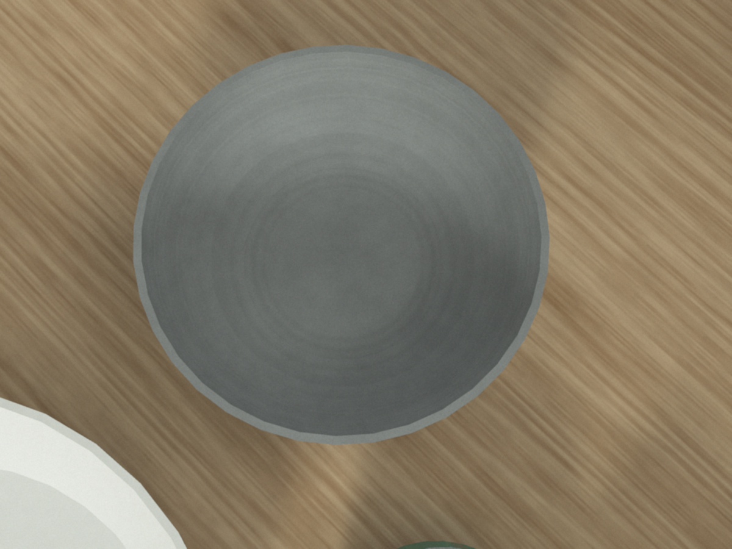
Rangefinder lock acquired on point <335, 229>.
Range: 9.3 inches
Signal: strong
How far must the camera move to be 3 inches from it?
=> Going by the figure you gave, it's 6.3 inches.
